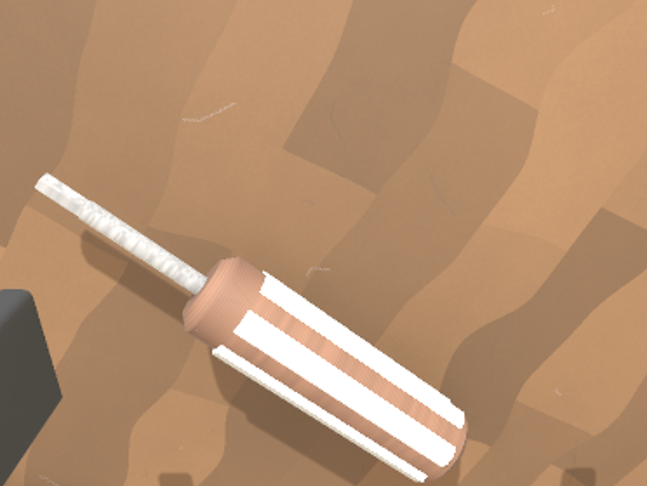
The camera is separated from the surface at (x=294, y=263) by 0.139 m.
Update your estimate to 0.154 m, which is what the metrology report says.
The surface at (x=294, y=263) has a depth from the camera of 0.154 m.
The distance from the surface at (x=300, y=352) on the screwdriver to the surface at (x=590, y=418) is 0.097 m.
